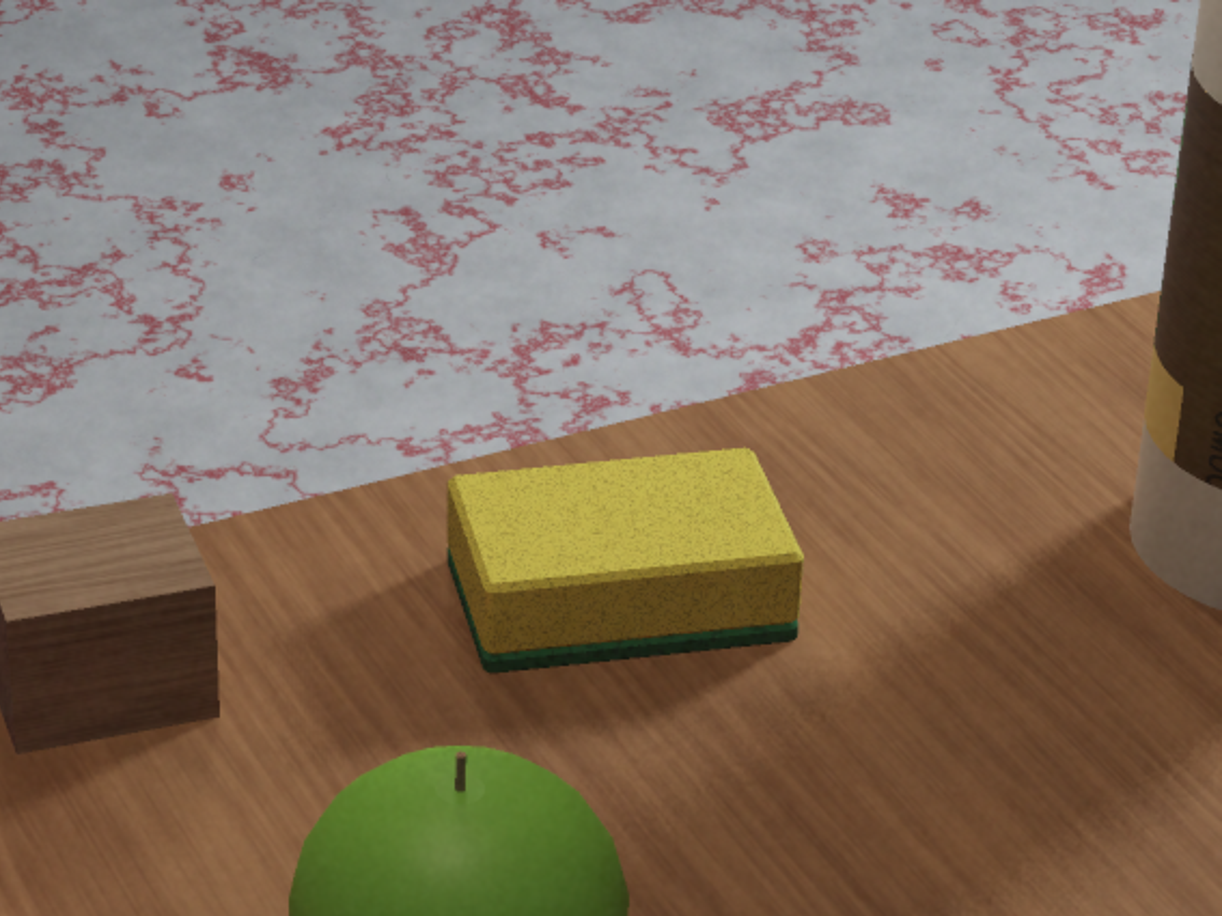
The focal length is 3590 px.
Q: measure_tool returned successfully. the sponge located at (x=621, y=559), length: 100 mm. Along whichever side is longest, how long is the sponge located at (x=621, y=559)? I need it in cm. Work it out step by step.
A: Actual span = 10.0 cm (given)
So the length is 10.0 cm.
